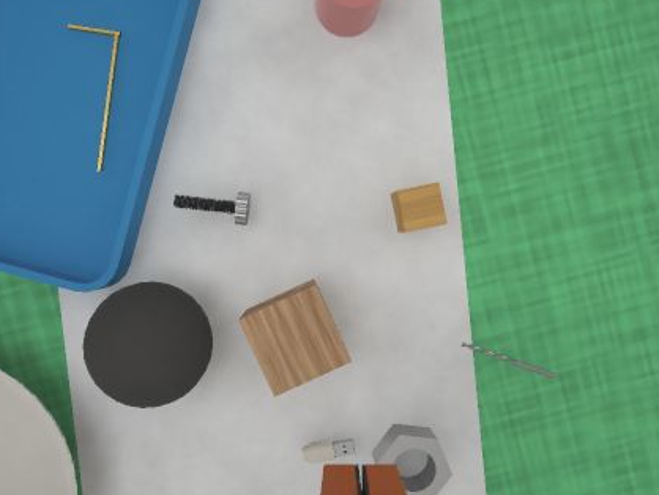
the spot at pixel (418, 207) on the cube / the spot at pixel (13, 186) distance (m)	0.234
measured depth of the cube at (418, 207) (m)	0.32
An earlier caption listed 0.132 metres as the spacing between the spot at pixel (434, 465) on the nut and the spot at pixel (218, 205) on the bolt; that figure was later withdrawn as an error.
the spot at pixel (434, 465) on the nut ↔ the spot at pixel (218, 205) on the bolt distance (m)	0.194
